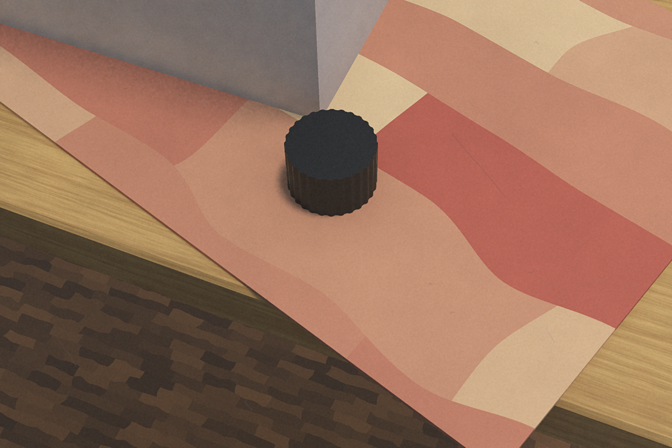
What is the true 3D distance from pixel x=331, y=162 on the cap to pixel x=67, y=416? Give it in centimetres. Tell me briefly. Somewhere around 95.4 cm.
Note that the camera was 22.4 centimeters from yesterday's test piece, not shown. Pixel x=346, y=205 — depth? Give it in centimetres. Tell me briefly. Estimated at 41.7 cm.
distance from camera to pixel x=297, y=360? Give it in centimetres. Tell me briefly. Roughly 131 cm.
